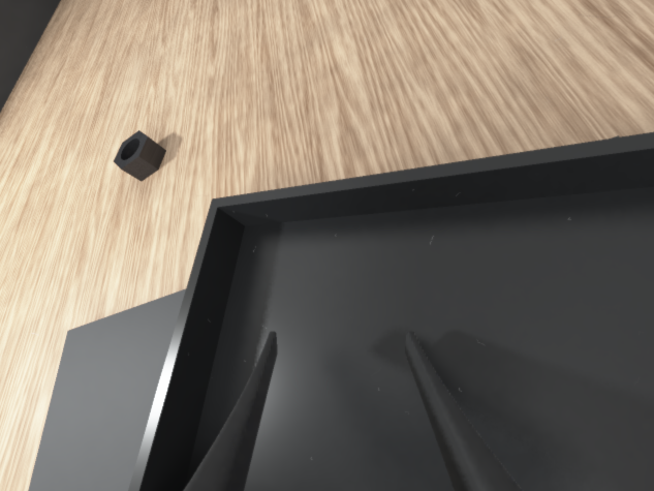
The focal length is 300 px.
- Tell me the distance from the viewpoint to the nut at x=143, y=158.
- 265 mm
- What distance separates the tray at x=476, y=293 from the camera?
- 128 mm
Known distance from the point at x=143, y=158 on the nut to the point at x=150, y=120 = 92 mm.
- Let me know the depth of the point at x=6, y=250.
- 355 mm
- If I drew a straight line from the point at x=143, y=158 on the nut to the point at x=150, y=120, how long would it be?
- 92 mm
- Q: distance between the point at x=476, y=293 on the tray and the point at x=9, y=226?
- 537 mm
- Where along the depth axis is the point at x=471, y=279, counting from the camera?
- 134 mm
